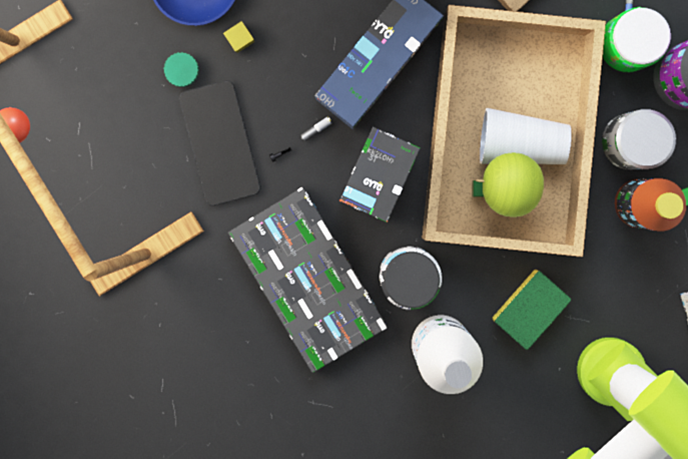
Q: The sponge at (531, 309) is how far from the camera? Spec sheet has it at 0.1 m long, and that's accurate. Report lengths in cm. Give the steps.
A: Physical size ≈ 10.0 cm (as stated)
Edges: (509, 334), (553, 284)
Size in pixels = √((553 − 509)² + (334 − 284)²) = 67 px
Focal length ≈ 1440 px
Distance = focal length × physical size ÷ size in pixels = 1440 × 10.0 ÷ 67 = 214.9 cm
